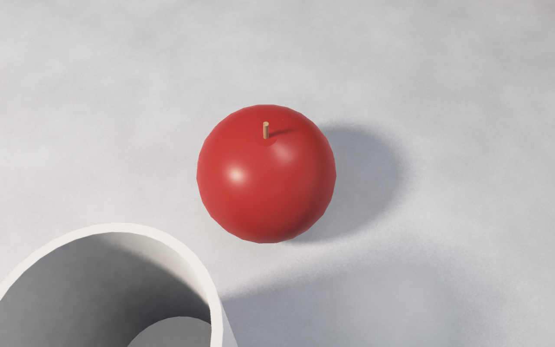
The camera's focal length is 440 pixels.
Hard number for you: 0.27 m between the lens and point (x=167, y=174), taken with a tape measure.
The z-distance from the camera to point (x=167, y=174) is 0.27 m.
